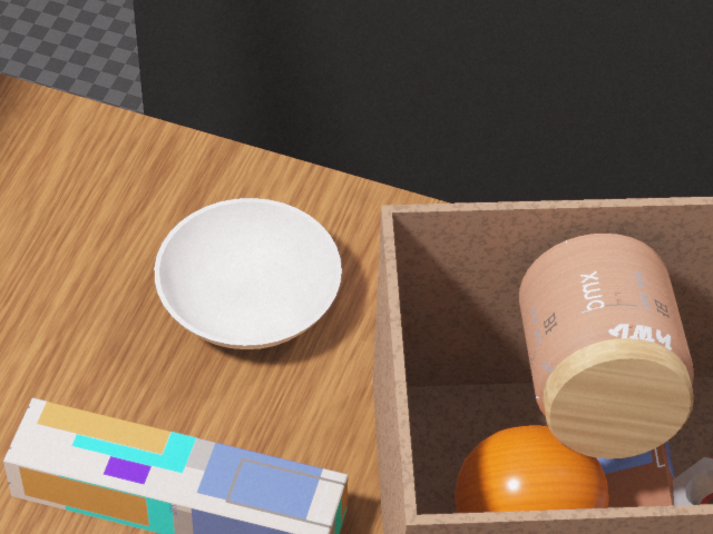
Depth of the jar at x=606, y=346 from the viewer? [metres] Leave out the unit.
0.99
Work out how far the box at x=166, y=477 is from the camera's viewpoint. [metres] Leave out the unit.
1.09
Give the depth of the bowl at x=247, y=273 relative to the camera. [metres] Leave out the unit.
1.23
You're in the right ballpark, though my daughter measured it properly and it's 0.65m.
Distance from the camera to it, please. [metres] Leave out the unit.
0.65
